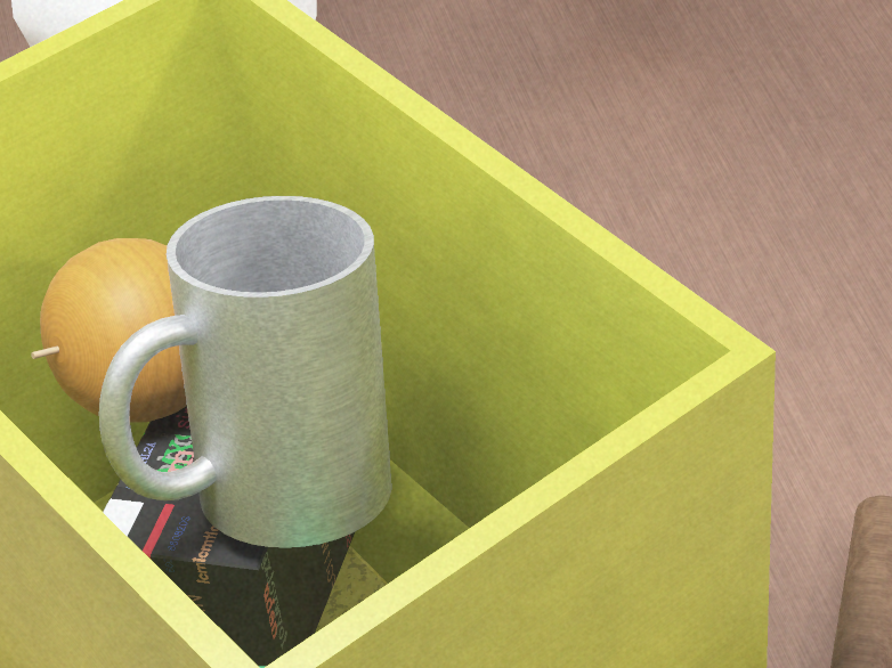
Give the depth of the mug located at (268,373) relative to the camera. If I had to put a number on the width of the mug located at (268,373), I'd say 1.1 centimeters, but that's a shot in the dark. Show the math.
True size ≈ 9.5 cm
Endpoints: (103, 384), (382, 364)
Size in pixels = √((382 − 103)² + (384 − 364)²) = 280 px
Focal length ≈ 2210 px
Distance from the camera = focal length × true size / size in pixels = 2210 × 9.5 / 280 = 75.0 cm
